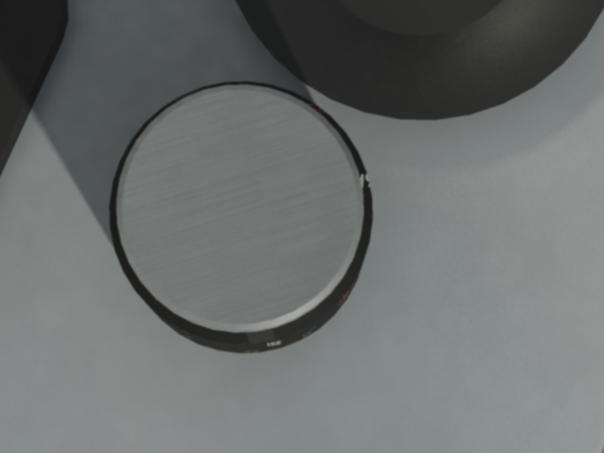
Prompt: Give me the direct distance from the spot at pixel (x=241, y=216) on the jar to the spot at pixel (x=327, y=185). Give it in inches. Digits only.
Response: 1.2

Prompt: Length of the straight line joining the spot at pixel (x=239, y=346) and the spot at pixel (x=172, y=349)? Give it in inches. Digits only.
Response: 3

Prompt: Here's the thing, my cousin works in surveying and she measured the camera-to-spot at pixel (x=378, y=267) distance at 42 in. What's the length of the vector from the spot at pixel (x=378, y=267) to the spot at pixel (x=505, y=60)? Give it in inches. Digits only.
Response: 3.4

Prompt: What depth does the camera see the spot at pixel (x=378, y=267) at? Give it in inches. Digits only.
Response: 42

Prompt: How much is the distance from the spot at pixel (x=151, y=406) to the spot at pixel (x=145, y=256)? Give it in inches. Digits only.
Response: 4.7

